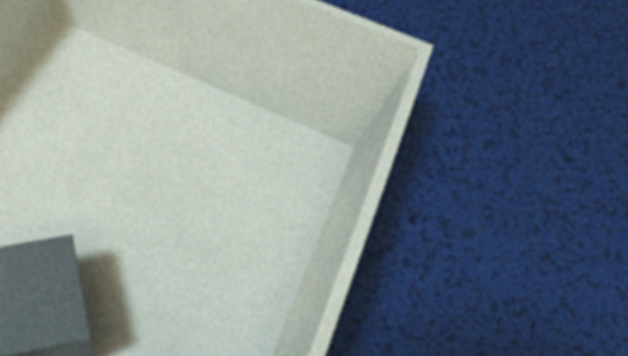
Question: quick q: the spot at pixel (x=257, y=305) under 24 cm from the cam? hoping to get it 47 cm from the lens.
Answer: nope

